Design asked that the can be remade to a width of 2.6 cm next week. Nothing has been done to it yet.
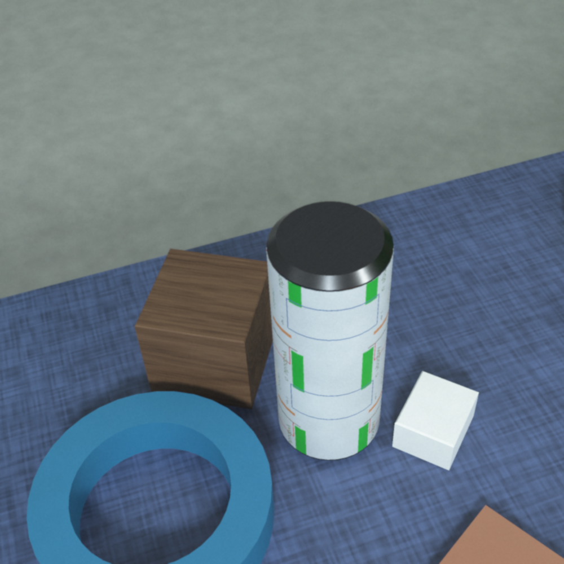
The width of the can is 5 cm.
